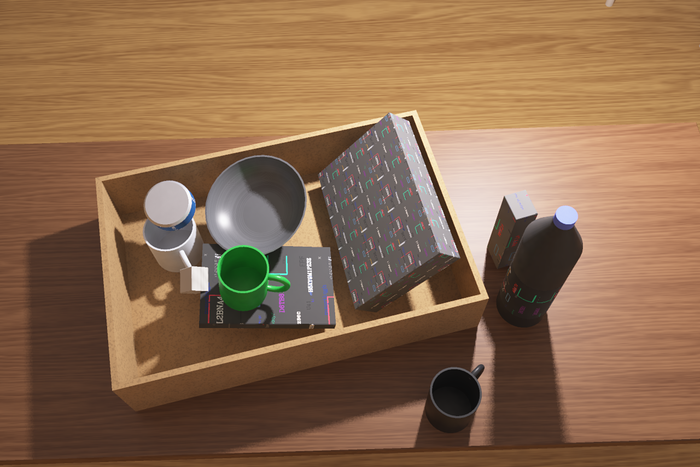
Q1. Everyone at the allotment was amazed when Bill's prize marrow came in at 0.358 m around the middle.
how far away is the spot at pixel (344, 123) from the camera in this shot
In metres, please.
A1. About 2.341 m.

